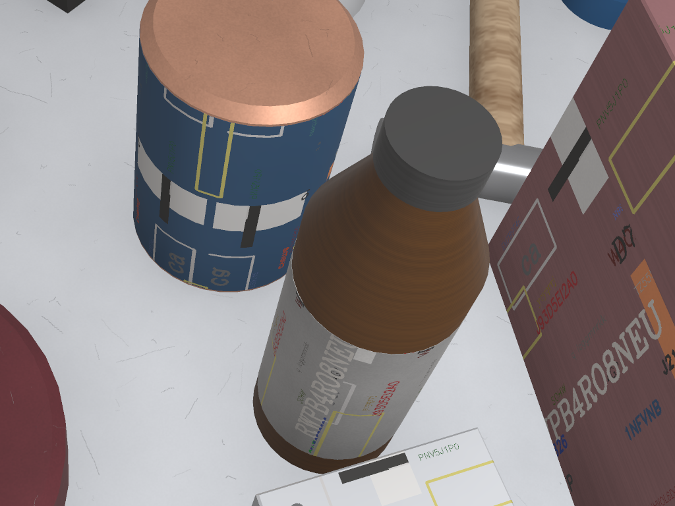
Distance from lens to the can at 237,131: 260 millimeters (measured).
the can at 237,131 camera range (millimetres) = 260
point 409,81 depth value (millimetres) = 403
